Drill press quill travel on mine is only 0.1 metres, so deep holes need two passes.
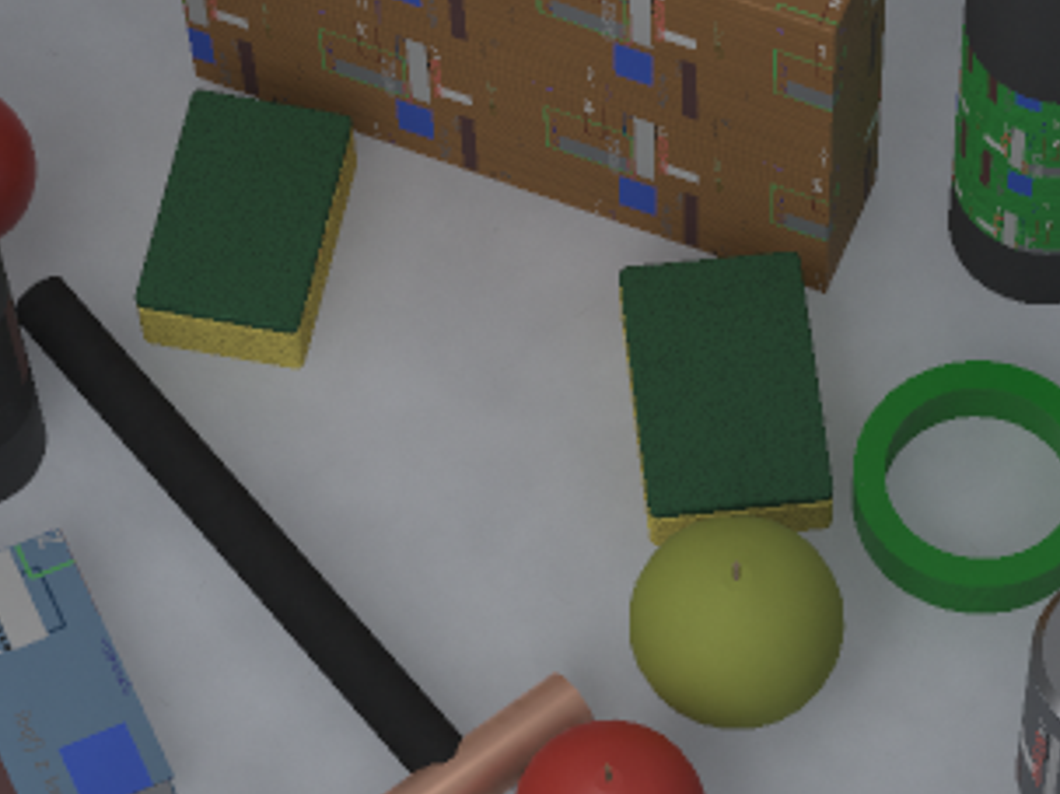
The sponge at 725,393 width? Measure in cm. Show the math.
Distance from the camera ≈ 196.4 cm
Edge pixels: (636, 409), (817, 386)
Size in the image = √((817 - 636)² + (409 - 386)²) = 182 px
Focal length ≈ 5010 px
Actual size = distance from the camera × size in the image / focal length = 196.4 × 182 / 5010 = 7.1 cm
